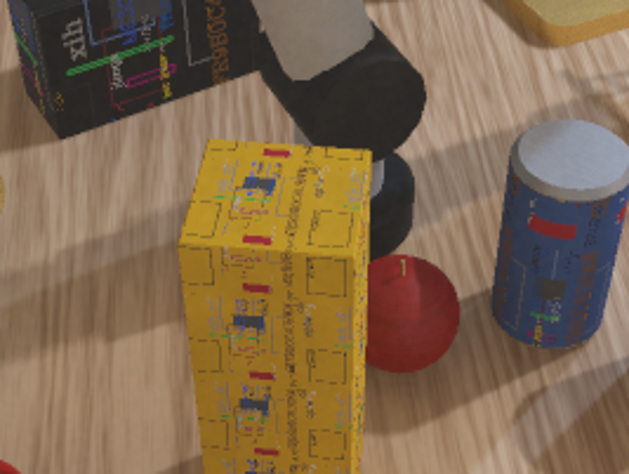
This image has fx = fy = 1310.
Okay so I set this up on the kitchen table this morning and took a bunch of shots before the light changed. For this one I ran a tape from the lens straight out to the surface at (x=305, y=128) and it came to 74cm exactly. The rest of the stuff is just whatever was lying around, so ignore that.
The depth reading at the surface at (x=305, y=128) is 74cm.
